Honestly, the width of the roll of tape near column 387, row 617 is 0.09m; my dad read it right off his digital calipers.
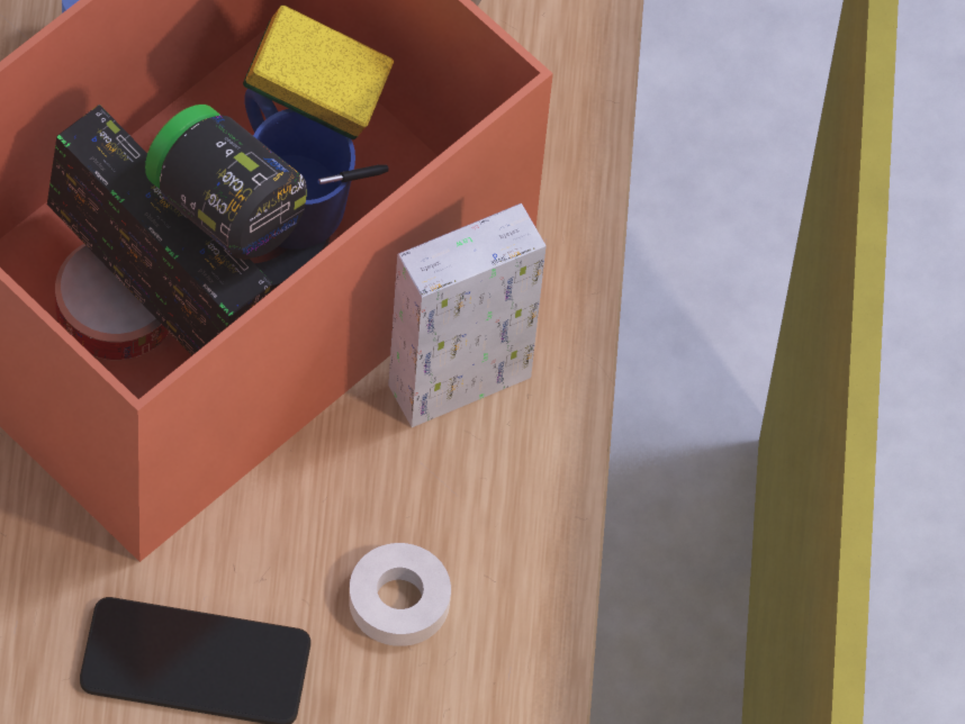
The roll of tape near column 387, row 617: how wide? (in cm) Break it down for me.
Actual span = 9.0 cm (your figure)
So the width is 9.0 cm.
